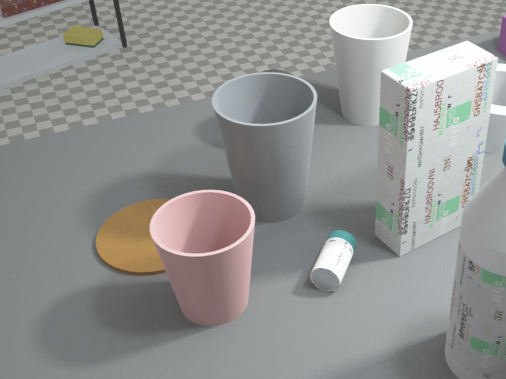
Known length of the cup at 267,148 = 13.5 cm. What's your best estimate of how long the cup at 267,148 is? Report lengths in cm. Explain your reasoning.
Real span: about 13.5 cm (from the question)
Answer: 13.5 cm
